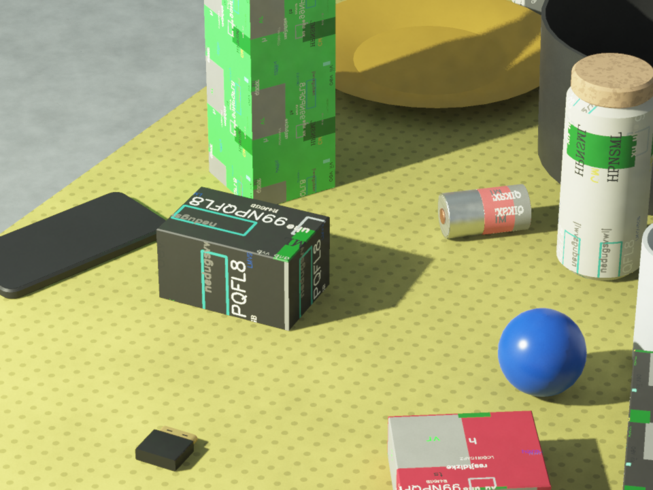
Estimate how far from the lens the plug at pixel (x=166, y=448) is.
About 1.36 metres
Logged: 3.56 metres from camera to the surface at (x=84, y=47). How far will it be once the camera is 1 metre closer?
2.56 metres
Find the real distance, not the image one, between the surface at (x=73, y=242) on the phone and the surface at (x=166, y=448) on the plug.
About 0.26 metres
